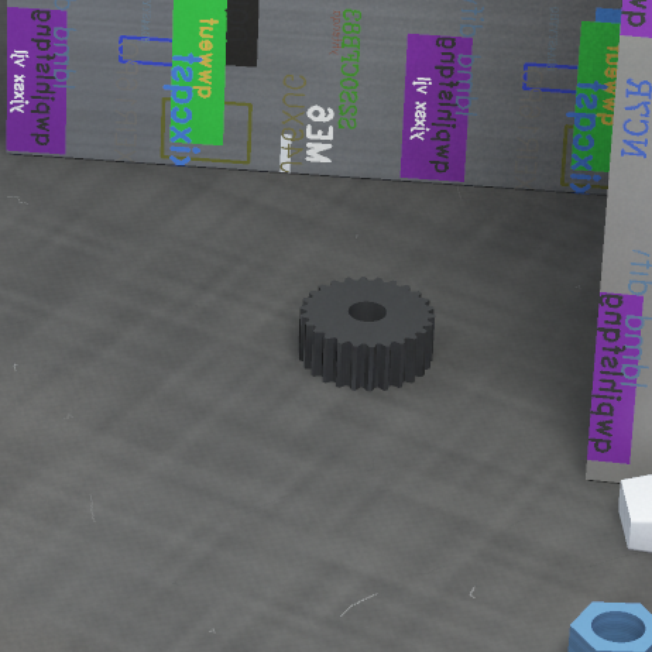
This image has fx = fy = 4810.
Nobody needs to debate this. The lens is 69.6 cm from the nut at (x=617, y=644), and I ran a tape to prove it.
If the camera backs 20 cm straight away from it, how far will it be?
89.6 cm
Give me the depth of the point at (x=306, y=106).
81.3 cm
